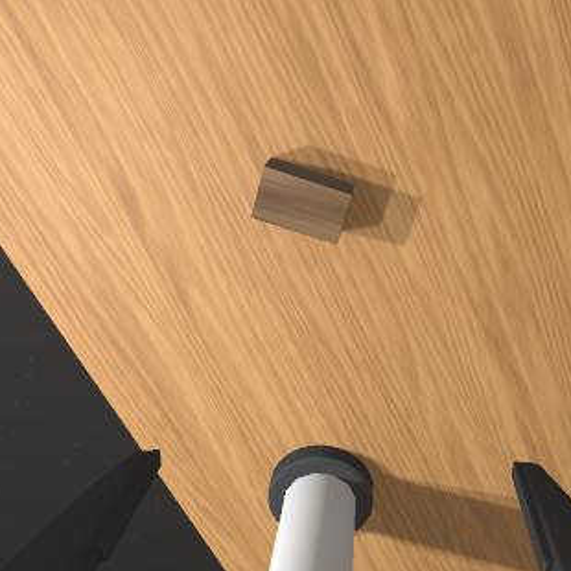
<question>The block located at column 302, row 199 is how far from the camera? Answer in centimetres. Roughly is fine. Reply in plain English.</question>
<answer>I'd estimate 43 cm.</answer>
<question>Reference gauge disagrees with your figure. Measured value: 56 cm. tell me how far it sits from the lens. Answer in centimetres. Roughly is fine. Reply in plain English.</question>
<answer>The camera is 56 cm from the block located at column 302, row 199.</answer>
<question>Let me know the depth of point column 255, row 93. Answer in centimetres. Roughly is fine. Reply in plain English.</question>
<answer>It's 58 cm away.</answer>
